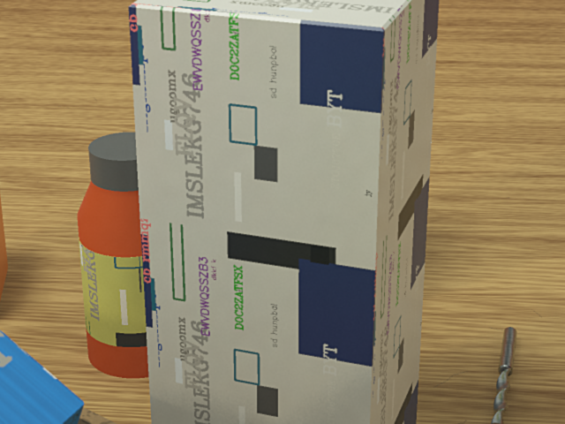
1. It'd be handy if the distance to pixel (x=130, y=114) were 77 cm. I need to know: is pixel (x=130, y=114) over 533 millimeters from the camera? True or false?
True.
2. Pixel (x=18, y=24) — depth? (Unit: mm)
Estimated at 967 millimeters.
